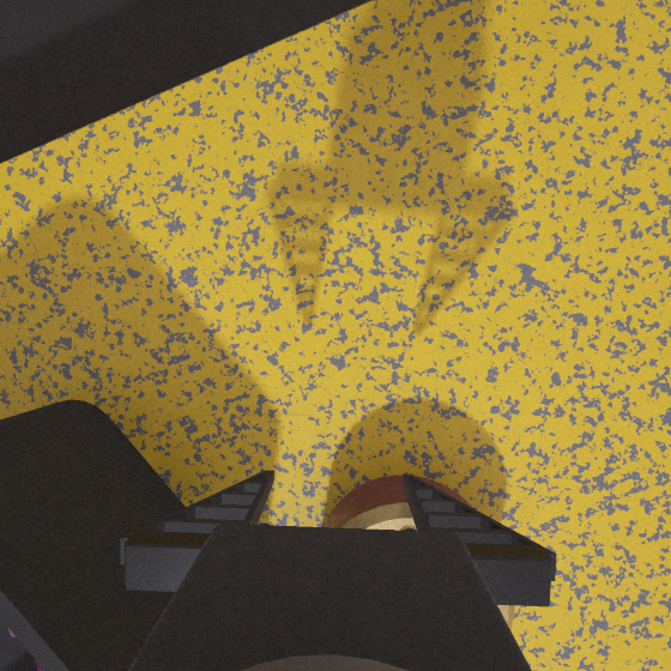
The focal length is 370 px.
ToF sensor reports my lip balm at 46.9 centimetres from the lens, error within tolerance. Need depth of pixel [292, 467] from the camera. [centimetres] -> 18.9 centimetres
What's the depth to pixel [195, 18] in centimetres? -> 46.5 centimetres
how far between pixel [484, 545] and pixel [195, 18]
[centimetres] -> 61.9 centimetres
